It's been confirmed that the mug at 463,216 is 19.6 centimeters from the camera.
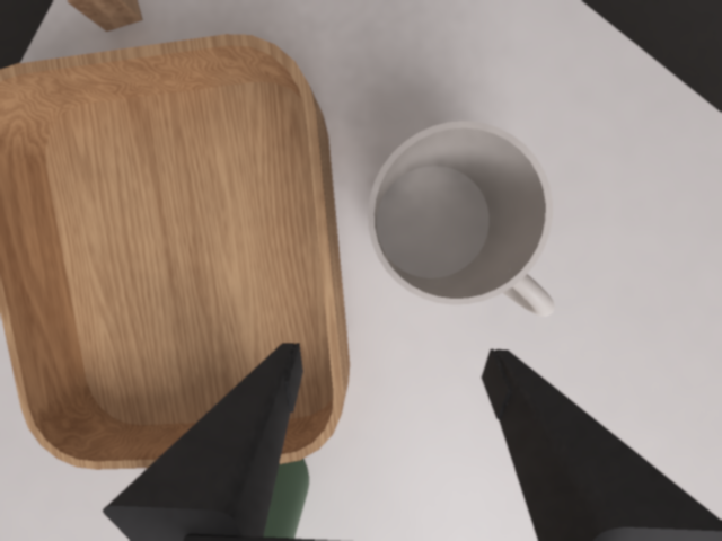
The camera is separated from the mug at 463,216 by 19.6 centimeters.
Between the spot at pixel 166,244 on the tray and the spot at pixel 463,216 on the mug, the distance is 20.4 centimeters.
